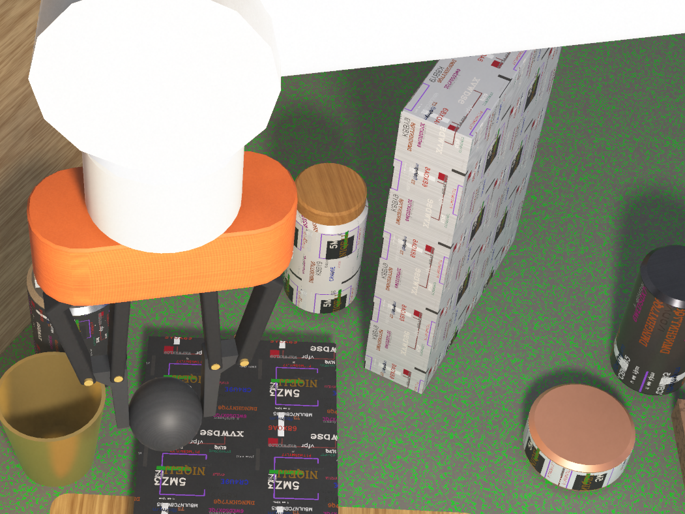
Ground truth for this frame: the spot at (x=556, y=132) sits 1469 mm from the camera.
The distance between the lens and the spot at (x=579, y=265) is 1359 mm.
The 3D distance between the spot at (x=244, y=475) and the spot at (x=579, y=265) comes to 383 mm.
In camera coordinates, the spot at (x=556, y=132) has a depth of 1469 mm.
